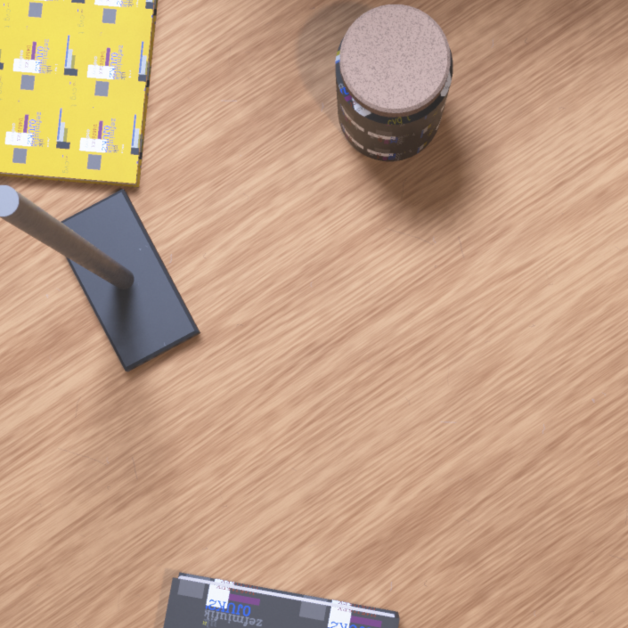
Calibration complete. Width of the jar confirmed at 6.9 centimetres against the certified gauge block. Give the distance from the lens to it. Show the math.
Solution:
Real size ~ 6.9 cm (given)
Edge pixels: (336, 82), (450, 82)
Size in the image = 450 - 336 = 114 px
Focal length ~ 1330 px
Depth = focal length * real size / size in the image = 1330 * 6.9 / 114 = 80.5 cm
